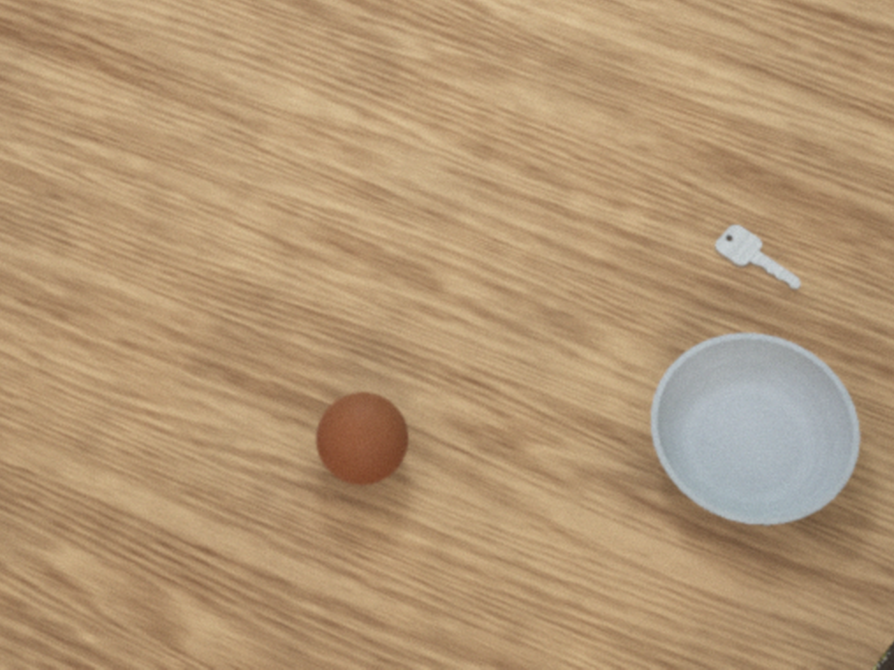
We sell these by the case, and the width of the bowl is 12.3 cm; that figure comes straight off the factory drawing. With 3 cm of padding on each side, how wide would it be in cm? 18.3
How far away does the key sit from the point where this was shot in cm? 103.6
